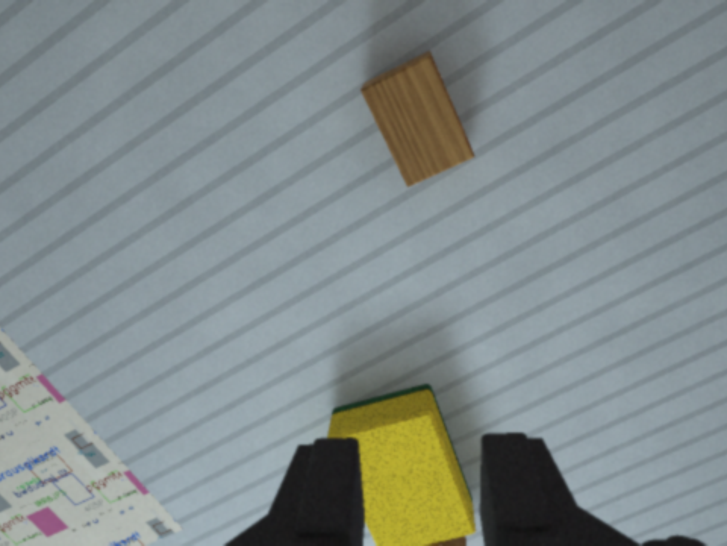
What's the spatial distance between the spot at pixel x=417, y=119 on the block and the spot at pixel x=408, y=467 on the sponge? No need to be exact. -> 0.22 m
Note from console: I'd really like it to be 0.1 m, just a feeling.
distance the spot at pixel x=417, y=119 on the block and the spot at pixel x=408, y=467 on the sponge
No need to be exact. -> 0.22 m
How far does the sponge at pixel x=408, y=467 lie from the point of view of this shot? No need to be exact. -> 0.39 m
